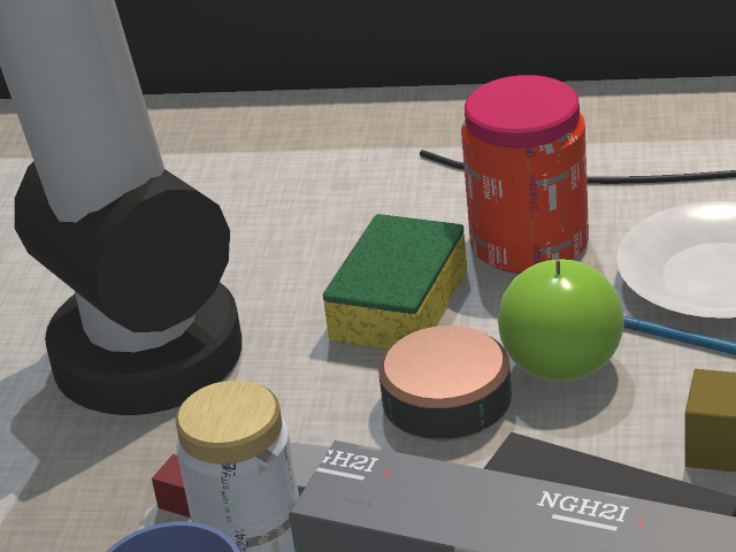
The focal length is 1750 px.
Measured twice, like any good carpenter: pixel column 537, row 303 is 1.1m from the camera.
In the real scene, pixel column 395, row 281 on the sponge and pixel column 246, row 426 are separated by 0.281m, point to point.
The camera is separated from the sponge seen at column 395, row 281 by 1.185m.
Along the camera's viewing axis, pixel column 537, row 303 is 1.1m out.
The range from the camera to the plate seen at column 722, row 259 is 1.229m.
